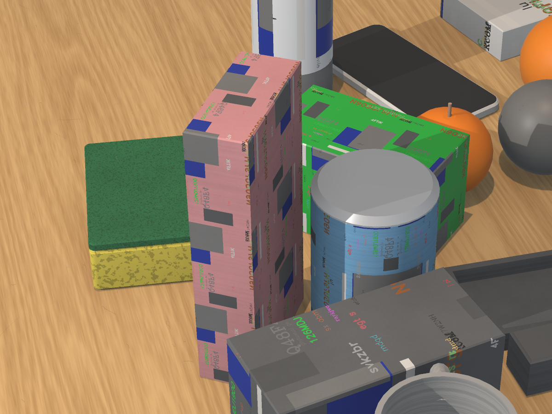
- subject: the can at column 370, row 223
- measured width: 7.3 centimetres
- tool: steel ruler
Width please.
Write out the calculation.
Actual size = 7.3 cm (from the question)
So the width is 7.3 cm.
